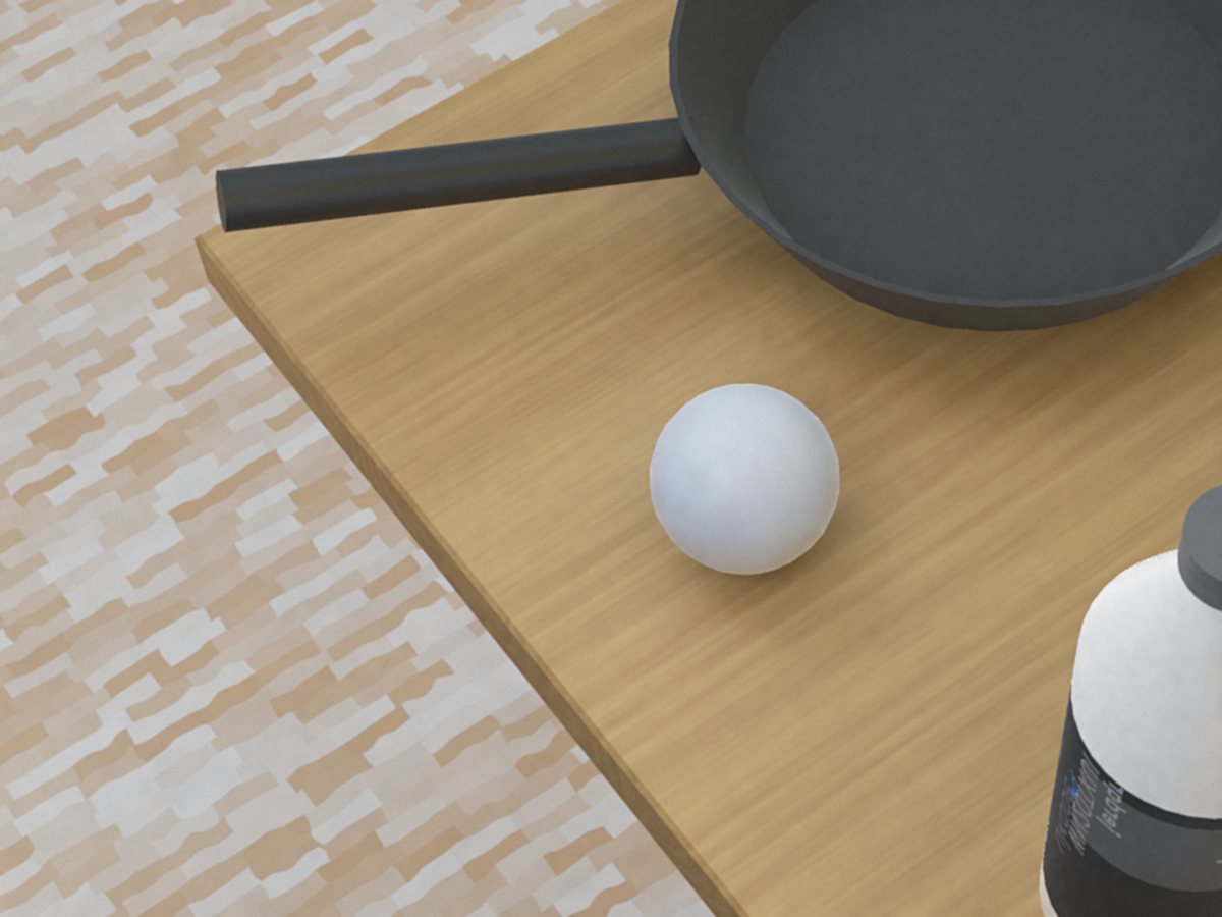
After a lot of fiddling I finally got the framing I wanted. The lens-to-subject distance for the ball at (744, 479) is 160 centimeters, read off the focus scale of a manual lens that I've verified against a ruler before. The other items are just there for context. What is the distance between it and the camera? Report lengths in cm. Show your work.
Depth = 160.0 cm (from the question)
There's nothing to calculate: the depth is 160.0 cm.
